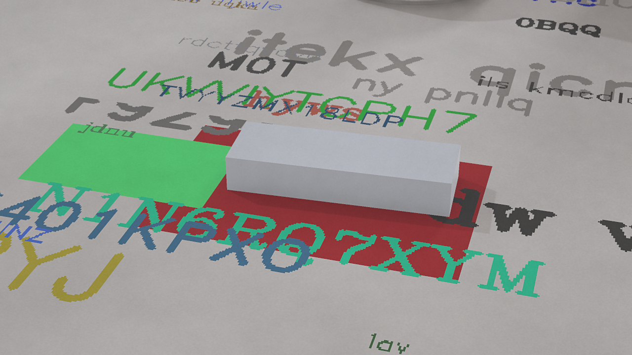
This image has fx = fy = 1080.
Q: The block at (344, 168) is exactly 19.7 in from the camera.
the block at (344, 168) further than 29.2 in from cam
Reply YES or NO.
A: NO
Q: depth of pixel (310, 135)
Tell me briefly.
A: Pixel (310, 135) sits 20.7 in from the camera.
